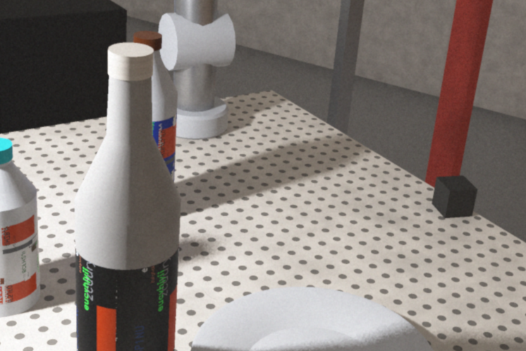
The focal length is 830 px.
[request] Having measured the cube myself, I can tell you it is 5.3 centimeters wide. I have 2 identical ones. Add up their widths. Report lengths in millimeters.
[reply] 106 mm
